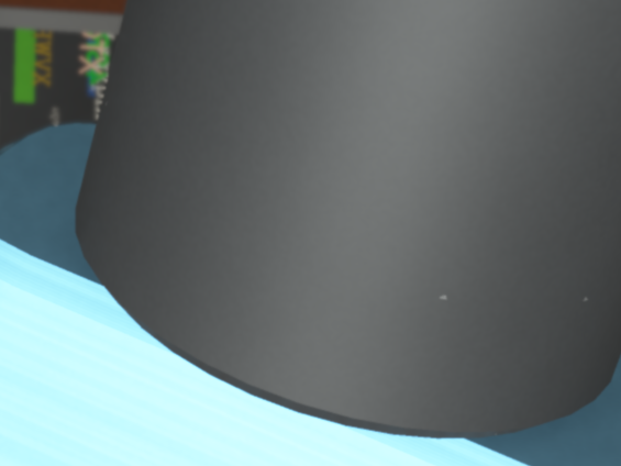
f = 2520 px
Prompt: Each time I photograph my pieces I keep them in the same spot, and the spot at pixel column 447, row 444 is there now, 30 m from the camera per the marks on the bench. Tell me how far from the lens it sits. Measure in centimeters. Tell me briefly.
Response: That 30 m doesn't fit this picture. I'd estimate 30.2 centimeters.

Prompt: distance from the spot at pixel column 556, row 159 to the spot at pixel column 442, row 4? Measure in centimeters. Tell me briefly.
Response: The distance is about 2.4 centimeters.

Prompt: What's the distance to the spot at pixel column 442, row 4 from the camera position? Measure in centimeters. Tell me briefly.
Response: The camera is 27.1 centimeters from the spot at pixel column 442, row 4.

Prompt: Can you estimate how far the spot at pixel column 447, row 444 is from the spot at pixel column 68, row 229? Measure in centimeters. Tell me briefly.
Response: Roughly 5.8 centimeters.

